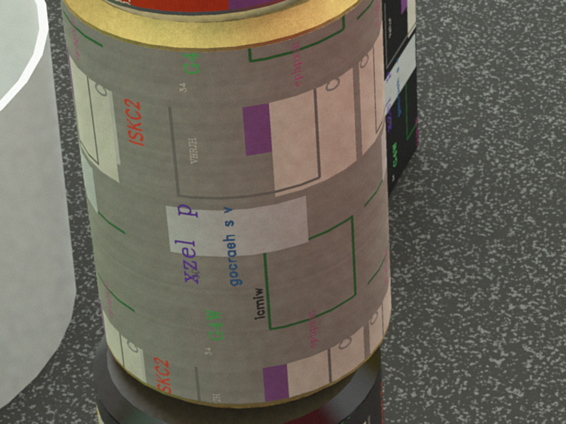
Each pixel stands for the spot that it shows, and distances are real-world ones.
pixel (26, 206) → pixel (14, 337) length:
5 centimeters.
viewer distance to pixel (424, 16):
96 centimeters.
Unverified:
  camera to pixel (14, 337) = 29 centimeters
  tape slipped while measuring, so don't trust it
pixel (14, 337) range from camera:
75 centimeters.
